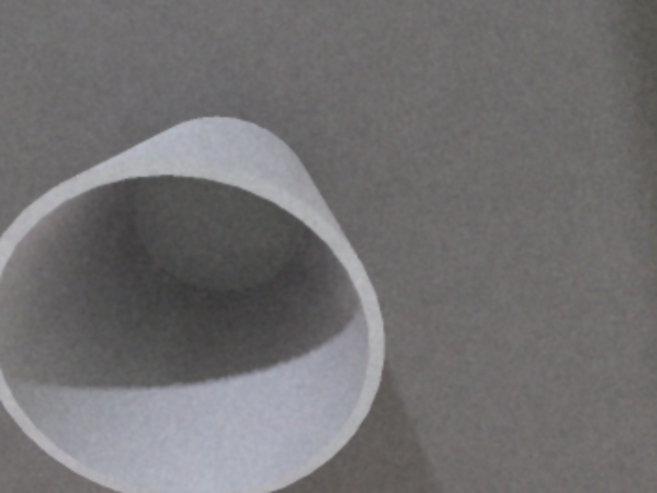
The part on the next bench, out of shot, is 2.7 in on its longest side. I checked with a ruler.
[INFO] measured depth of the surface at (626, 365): 9.2 in
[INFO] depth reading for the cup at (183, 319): 7.8 in
